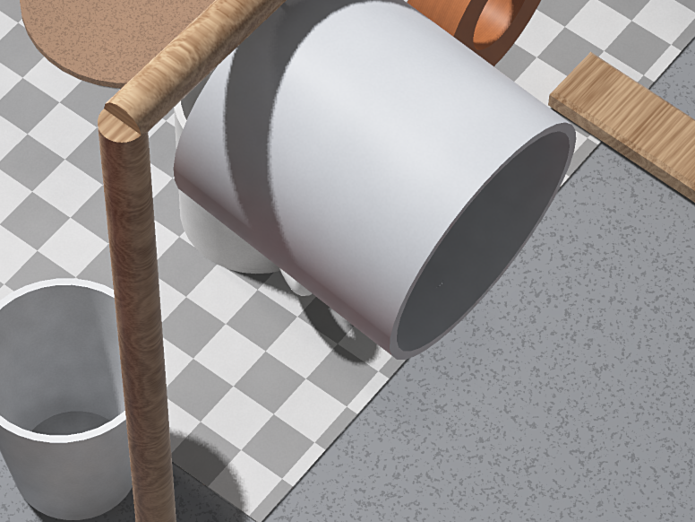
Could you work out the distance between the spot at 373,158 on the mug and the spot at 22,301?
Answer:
Going straight from the spot at 373,158 on the mug to the spot at 22,301 covers 39.5 cm.
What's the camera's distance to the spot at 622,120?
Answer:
Seen from the camera, the spot at 622,120 lies at a depth of 132.6 cm.
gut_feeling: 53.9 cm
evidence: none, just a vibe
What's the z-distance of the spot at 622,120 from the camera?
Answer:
The distance from the camera to the spot at 622,120 is 132.6 cm.
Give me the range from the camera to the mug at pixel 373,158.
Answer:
The depth of the mug at pixel 373,158 is 82.4 cm.
